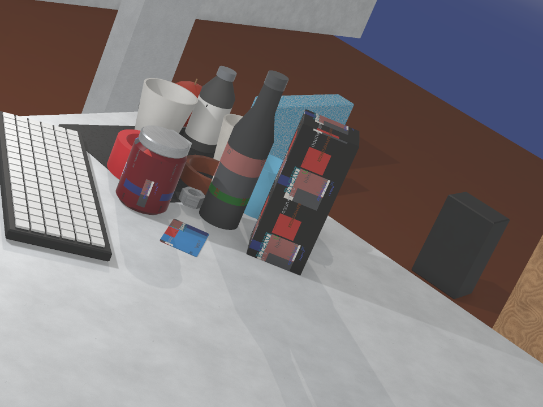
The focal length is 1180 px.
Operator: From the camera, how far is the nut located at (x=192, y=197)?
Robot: 1.683 m.
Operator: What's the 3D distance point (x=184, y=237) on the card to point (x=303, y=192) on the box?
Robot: 0.172 m.
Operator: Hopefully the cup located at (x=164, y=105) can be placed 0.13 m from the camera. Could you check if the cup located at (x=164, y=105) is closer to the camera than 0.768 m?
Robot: No.
